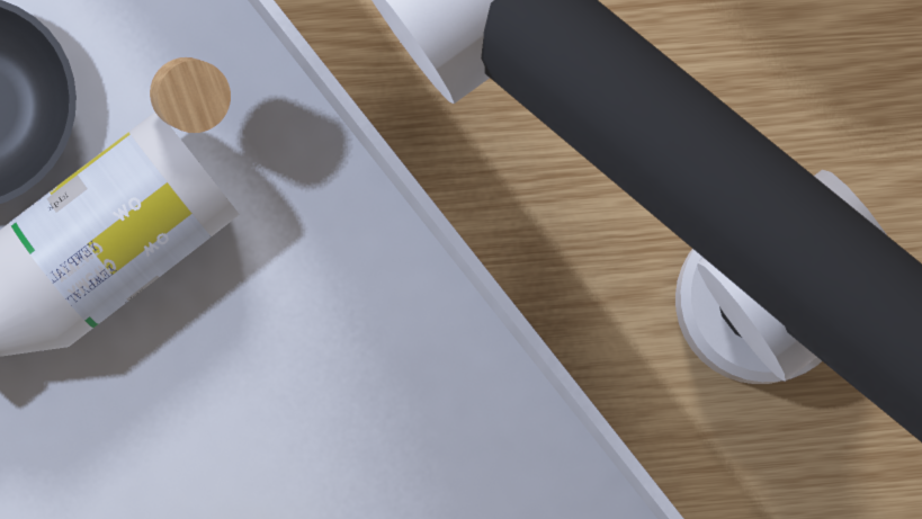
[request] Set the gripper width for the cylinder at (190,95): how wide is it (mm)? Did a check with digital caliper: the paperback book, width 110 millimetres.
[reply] 32 millimetres
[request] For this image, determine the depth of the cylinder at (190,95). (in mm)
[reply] 1110 millimetres
